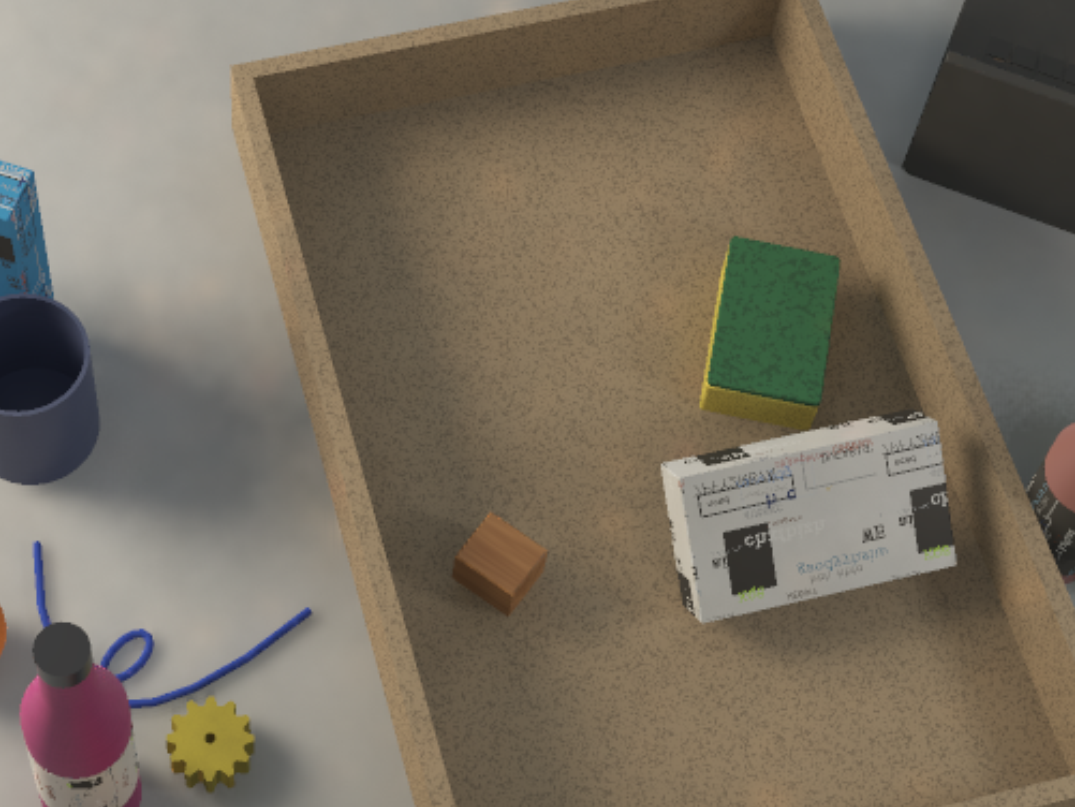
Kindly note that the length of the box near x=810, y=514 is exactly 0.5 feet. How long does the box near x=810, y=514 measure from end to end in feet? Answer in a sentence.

That's given as 0.5 feet.

